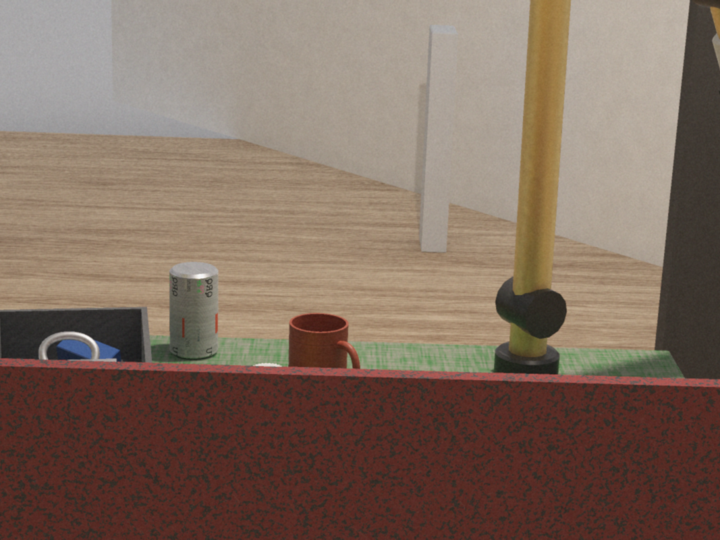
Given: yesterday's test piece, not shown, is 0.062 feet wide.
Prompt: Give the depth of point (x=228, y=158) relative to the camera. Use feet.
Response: 20 feet.

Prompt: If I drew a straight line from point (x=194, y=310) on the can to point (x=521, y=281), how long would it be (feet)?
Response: 1.4 feet.

